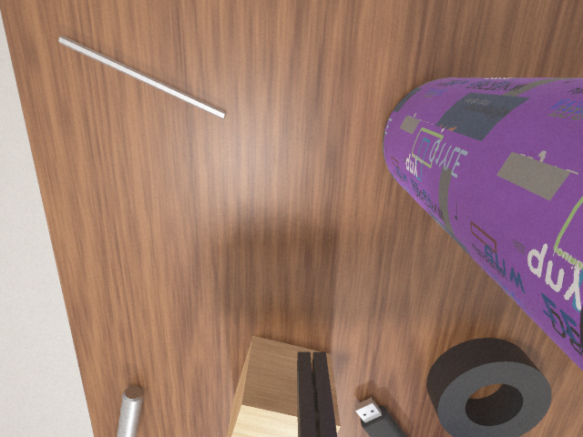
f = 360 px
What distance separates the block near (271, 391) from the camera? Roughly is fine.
roughly 7 inches
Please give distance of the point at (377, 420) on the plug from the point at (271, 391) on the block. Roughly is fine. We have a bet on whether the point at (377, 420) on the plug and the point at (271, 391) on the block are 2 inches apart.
roughly 3 inches
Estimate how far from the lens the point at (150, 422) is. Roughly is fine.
roughly 9 inches
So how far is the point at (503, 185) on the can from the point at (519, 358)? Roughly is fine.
roughly 7 inches
